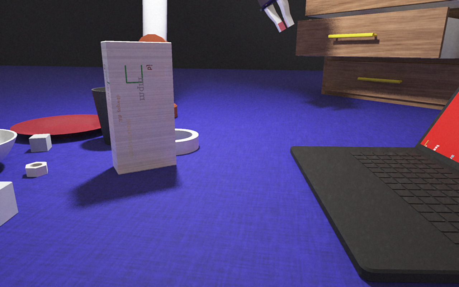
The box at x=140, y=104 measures 0.093 meters across.
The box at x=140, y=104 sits 0.447 meters from the camera.
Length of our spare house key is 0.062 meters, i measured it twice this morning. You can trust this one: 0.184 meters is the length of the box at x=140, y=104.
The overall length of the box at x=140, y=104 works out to 0.184 meters.
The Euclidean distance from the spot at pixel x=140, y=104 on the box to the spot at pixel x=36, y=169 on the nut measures 0.172 meters.
